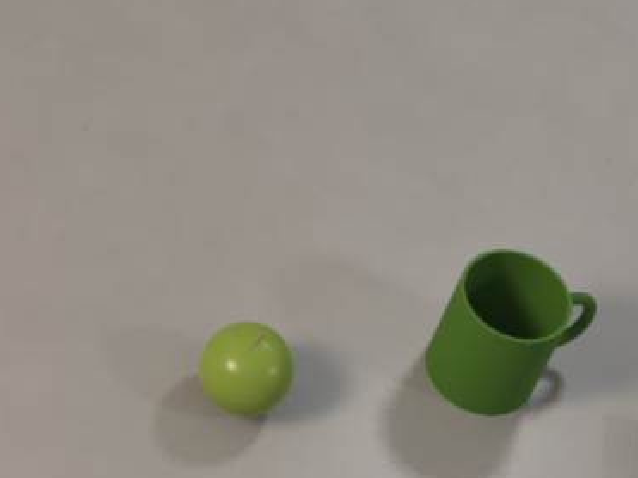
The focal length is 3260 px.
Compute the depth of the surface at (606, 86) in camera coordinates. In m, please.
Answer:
2.69 metres
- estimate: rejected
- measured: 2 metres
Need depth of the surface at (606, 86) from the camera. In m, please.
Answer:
2 metres
